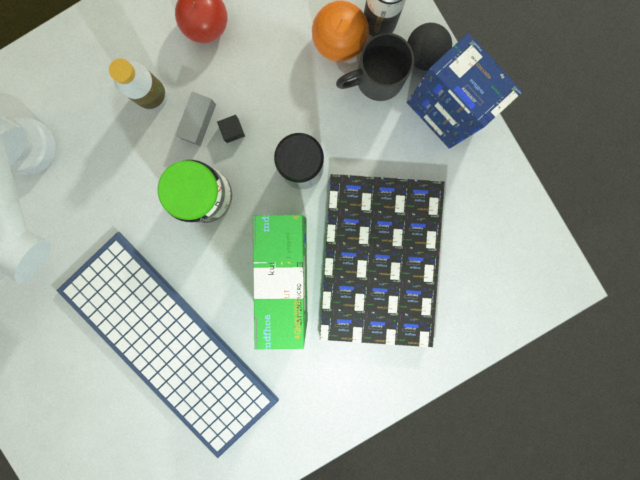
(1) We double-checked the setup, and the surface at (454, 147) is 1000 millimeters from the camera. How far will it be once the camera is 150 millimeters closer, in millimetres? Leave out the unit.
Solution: 850
